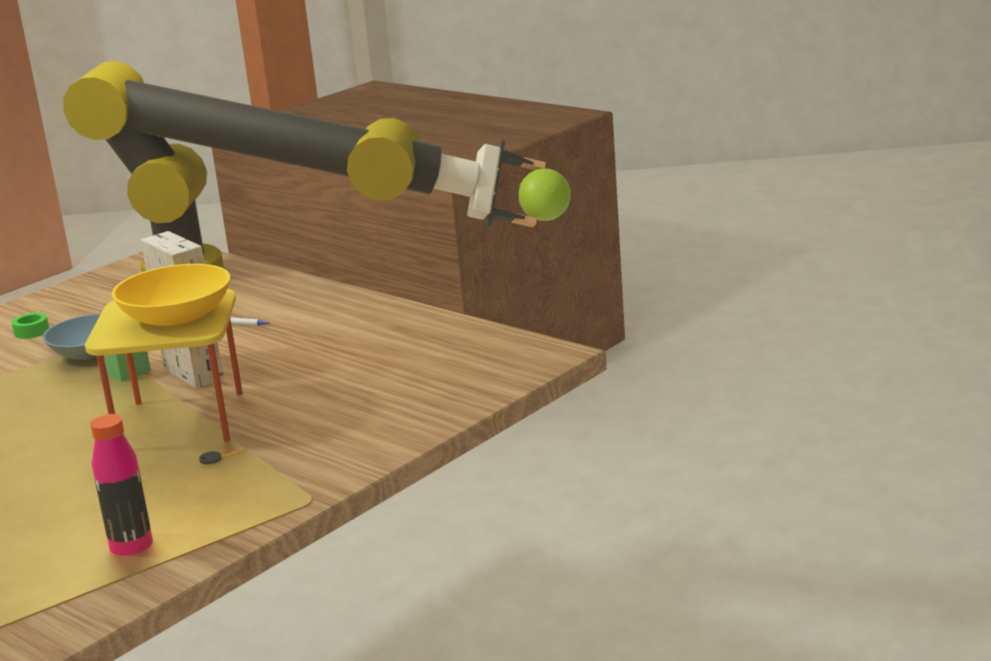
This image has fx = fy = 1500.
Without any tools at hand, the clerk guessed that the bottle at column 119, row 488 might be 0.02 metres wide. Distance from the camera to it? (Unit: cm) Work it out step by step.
Real span ≈ 4.2 cm
Edges: (97, 489), (141, 480)
Span in the image = sqrt((141 - 97)^2 + (489 - 480)^2) = 45 px
Distance from the camera = focal length * real span / span in the image = 1500 * 4.2 / 45 = 140.0 cm
